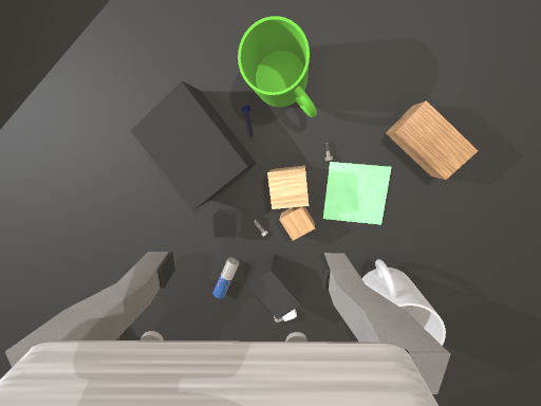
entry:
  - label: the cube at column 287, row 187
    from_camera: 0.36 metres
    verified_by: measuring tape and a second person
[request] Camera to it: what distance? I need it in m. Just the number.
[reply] 0.36
